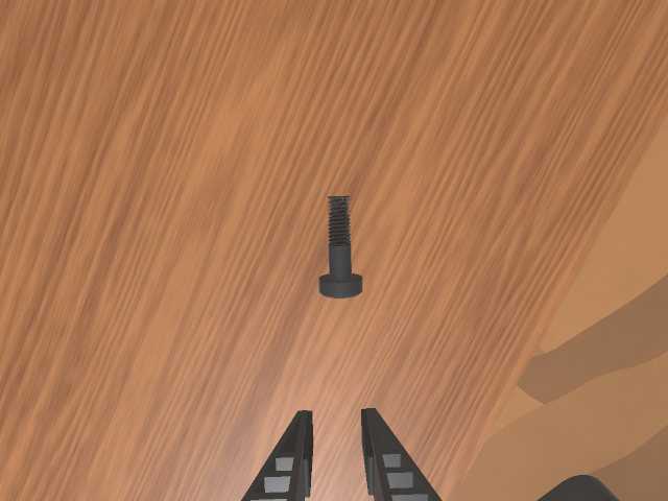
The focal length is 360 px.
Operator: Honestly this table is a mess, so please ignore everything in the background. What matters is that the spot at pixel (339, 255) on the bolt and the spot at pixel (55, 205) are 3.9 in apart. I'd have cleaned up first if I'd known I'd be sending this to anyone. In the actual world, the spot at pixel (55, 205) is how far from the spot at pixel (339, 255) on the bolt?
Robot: 3.9 in.
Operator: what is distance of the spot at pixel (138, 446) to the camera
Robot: 5.5 in.
